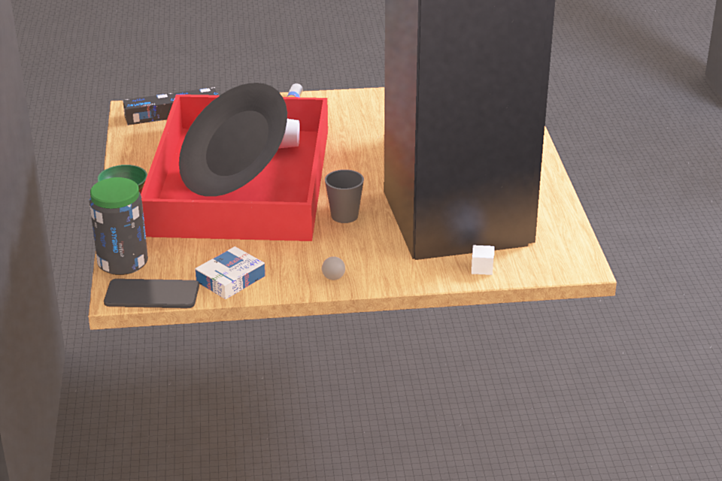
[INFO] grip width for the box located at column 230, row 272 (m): 0.1
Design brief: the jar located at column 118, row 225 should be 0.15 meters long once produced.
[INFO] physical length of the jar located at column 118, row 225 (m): 0.16
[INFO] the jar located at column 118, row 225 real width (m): 0.08
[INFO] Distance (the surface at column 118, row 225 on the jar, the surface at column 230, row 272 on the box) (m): 0.2
